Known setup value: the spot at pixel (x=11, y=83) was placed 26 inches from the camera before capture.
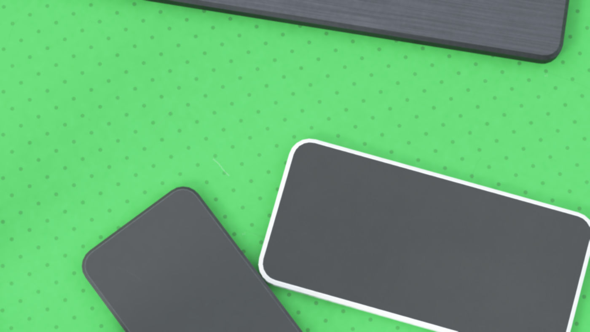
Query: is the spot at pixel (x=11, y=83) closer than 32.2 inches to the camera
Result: Yes
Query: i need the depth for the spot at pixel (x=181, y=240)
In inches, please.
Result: 25.4 inches
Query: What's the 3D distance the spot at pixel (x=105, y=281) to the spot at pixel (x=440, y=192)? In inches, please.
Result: 4.8 inches
